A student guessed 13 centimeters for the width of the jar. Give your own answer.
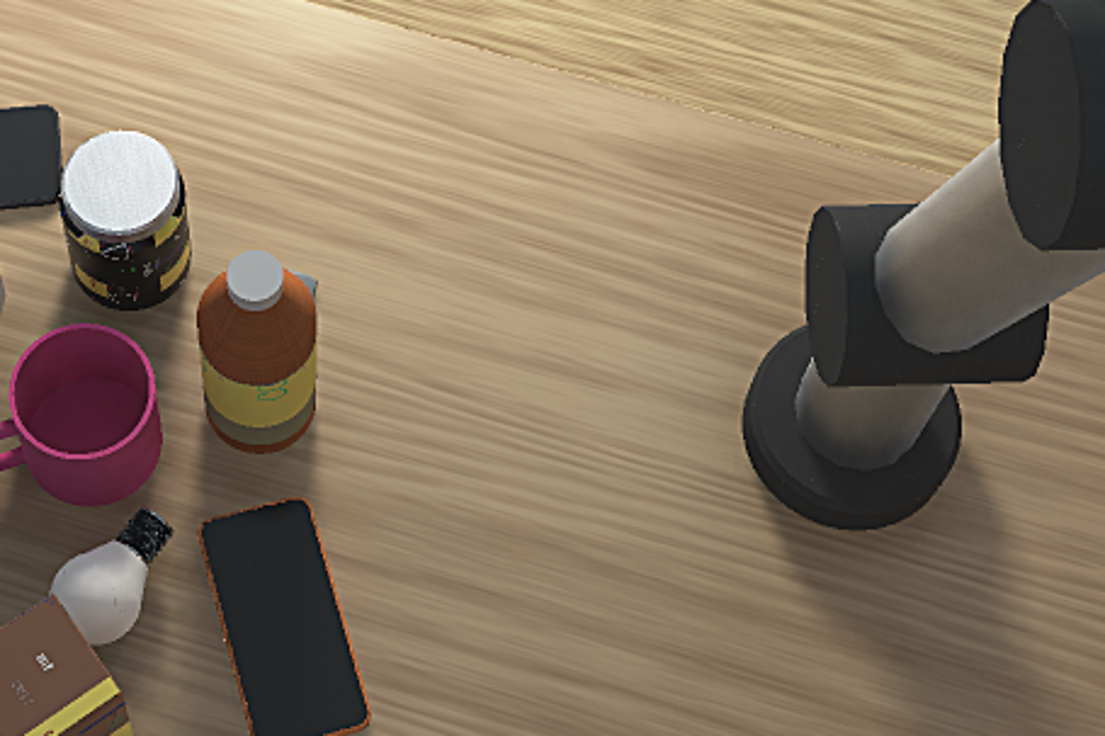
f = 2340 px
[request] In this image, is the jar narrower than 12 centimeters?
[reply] yep
